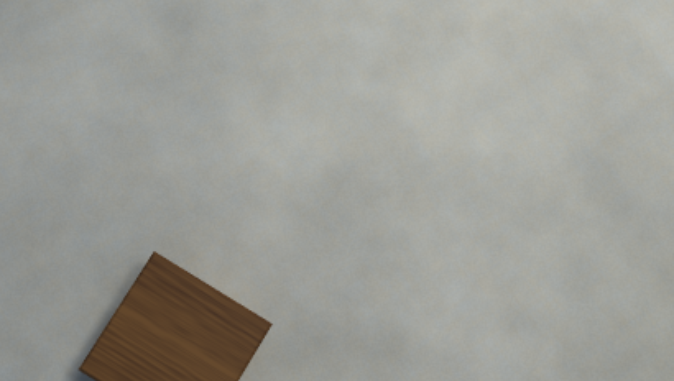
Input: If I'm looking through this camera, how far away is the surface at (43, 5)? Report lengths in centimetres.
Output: About 30.8 cm from the camera.
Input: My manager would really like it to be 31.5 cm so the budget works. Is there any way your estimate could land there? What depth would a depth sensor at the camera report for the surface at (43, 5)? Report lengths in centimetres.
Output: Somewhere near 30.8 cm.
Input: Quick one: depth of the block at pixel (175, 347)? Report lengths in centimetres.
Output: It's 25.8 cm away.
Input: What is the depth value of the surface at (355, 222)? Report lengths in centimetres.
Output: That's 30.8 cm.
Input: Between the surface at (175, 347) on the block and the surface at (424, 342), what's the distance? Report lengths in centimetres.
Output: approx 9.6 cm
